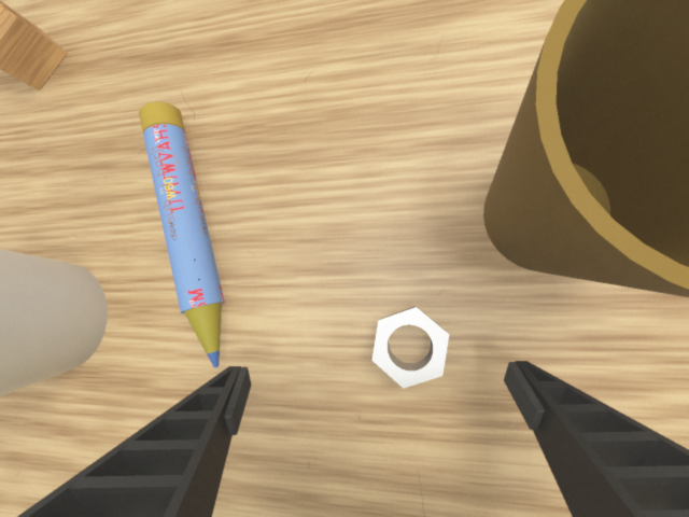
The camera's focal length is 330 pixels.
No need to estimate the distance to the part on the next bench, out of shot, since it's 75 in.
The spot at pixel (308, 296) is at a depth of 5.7 in.
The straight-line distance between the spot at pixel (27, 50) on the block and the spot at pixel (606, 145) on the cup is 10.4 in.
